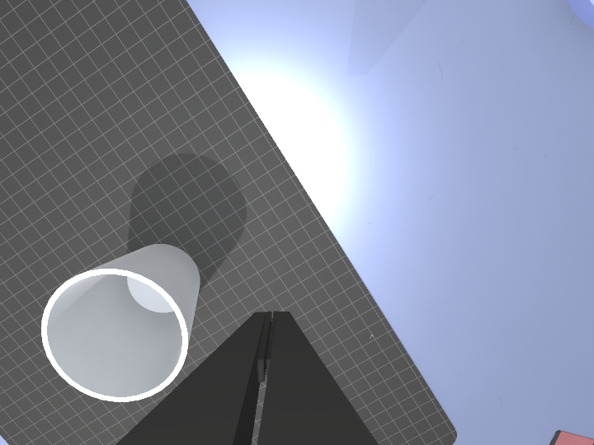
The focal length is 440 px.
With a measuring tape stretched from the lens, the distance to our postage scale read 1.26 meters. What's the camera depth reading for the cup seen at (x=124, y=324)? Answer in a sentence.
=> In camera coordinates, the cup seen at (x=124, y=324) has a depth of 0.3 meters.
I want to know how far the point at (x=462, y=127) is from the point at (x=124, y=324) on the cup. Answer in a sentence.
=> Between the point at (x=124, y=324) on the cup and the point at (x=462, y=127), the distance is 0.27 meters.
